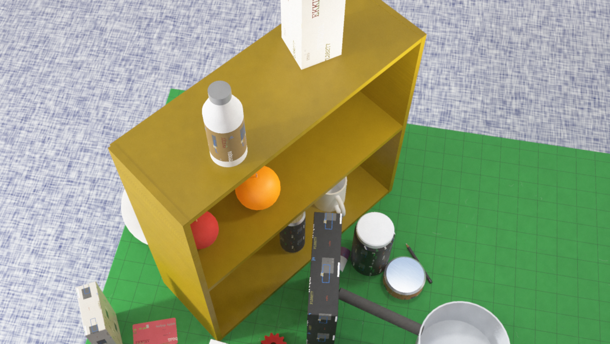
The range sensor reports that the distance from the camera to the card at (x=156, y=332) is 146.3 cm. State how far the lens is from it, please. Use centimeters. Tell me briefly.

From what you told me, 146.3 cm.

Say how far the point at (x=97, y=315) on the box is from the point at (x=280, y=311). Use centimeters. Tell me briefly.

It comes to 36.9 cm.

